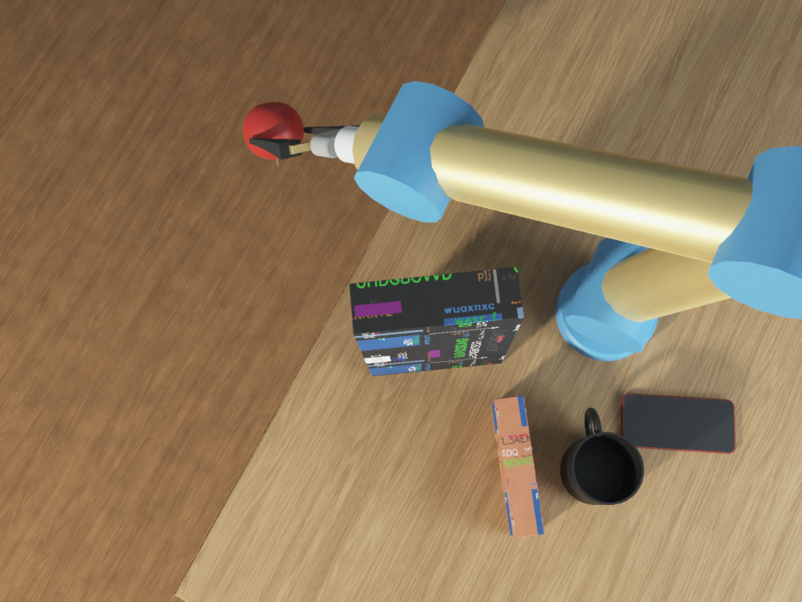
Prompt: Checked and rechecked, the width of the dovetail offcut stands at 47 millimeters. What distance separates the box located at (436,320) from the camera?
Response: I'd estimate 907 millimeters.

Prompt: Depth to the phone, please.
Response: Somewhere near 1162 millimeters.

